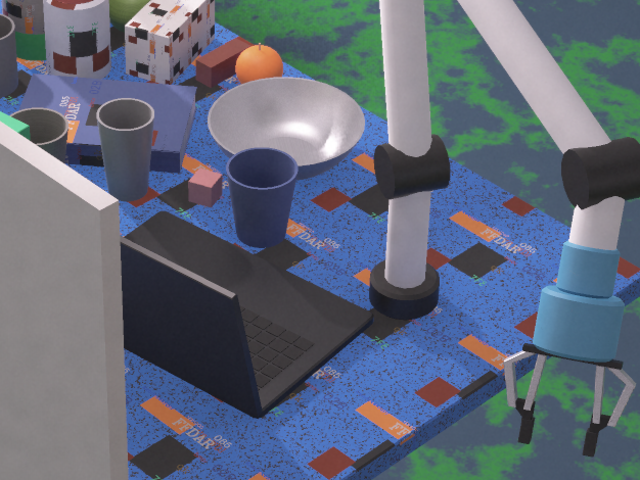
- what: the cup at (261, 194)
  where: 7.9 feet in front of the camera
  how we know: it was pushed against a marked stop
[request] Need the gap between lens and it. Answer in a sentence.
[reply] The depth is 7.9 feet.
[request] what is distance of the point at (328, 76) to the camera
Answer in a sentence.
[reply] The depth is 13.2 feet.
